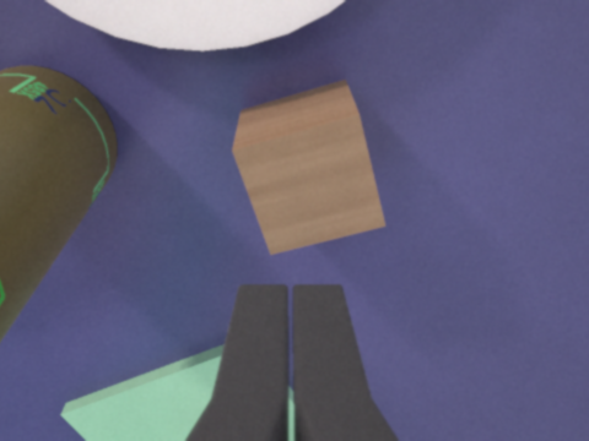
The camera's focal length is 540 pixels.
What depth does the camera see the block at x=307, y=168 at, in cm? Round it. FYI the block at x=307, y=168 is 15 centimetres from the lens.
15 centimetres
